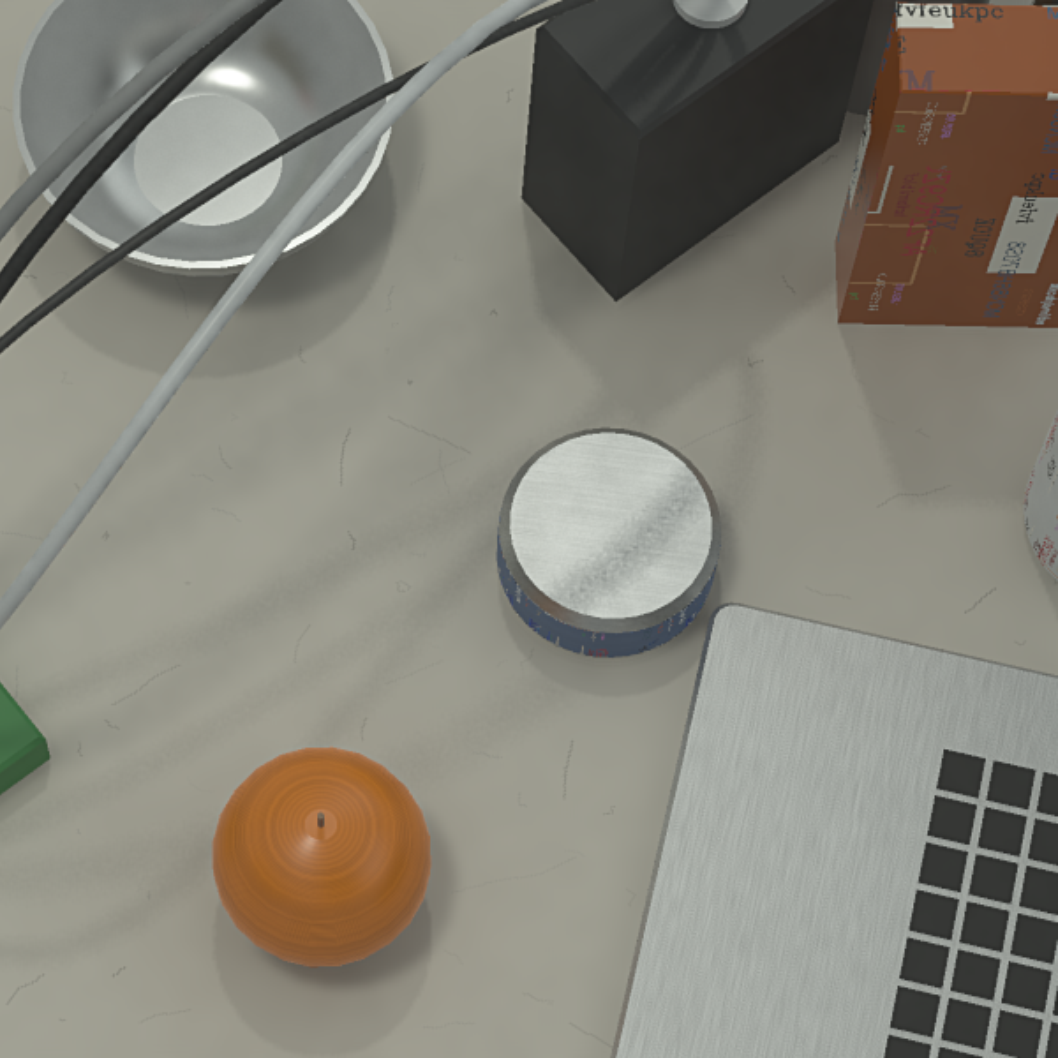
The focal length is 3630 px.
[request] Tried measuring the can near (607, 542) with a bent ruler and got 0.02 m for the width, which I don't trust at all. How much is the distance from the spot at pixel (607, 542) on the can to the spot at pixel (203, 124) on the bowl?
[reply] approximately 0.26 m
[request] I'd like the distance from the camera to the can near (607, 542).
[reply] approximately 1.38 m
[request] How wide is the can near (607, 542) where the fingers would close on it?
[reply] approximately 0.08 m
